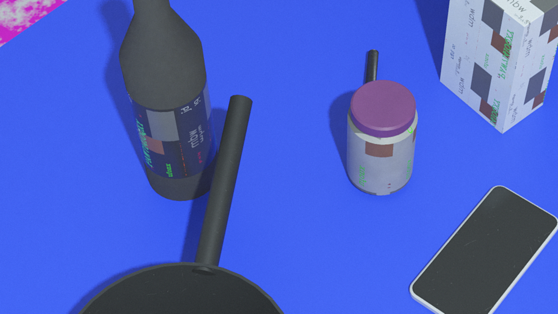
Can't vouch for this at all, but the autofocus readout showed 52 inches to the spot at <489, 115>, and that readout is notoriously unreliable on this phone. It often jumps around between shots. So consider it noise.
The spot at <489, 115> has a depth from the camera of 44.8 inches.
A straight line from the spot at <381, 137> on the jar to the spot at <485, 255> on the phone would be 6.1 inches long.
